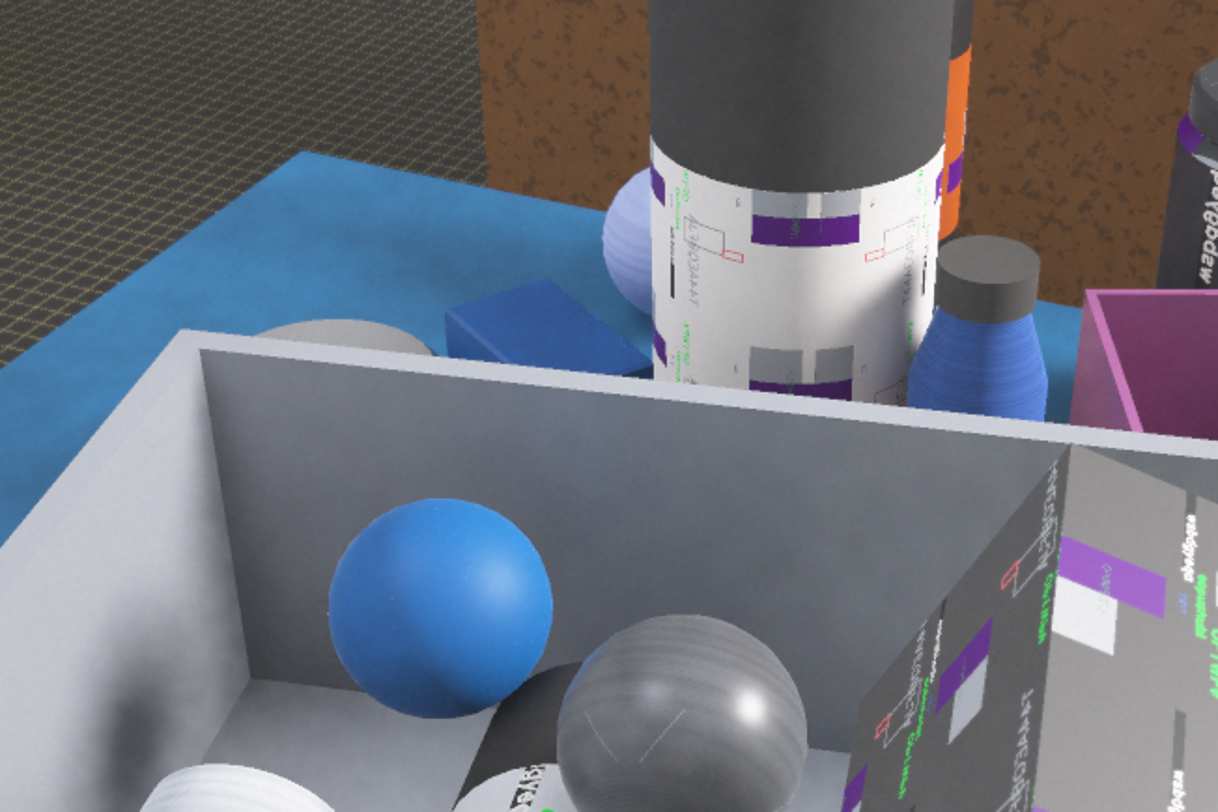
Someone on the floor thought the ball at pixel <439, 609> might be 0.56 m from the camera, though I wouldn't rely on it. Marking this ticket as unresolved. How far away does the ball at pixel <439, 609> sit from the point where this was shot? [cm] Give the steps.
Actual size ~ 5.5 cm
Edge pixels: (329, 608), (552, 608)
Apparent size = 552 - 329 = 223 px
Focal length ~ 2080 px
Depth = focal length * actual size / apparent size = 2080 * 5.5 / 223 = 51.3 cm
